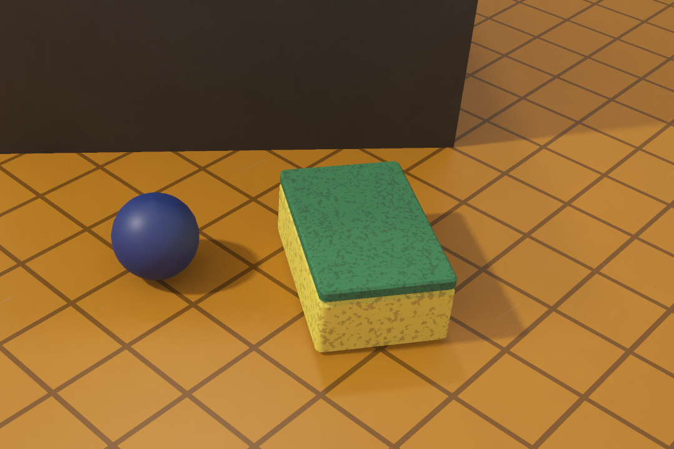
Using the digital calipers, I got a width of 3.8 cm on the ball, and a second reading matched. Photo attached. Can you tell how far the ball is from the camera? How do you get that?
Physical span ≈ 3.8 cm (as stated)
Endpoints: (111, 236), (198, 236)
Apparent span = 198 - 111 = 87 px
Focal length ≈ 1010 px
Depth = focal length · physical span / apparent span = 1010 · 3.8 / 87 = 44.1 cm
